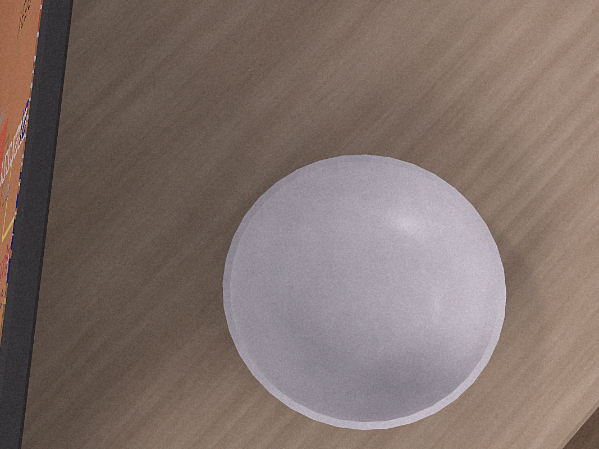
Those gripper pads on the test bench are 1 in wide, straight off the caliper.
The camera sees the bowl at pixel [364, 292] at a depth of 24 in.
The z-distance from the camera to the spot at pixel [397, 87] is 26 in.
